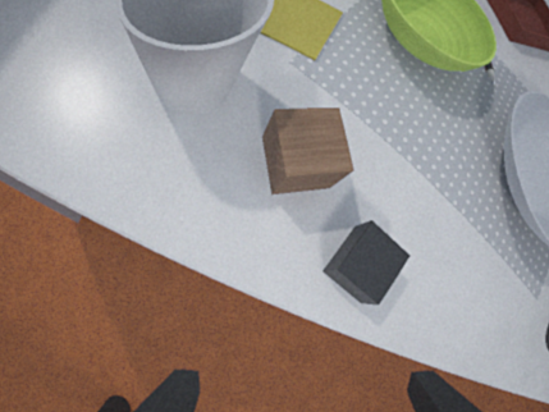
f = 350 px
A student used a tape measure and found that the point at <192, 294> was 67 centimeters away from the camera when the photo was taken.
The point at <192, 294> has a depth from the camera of 67 centimeters.
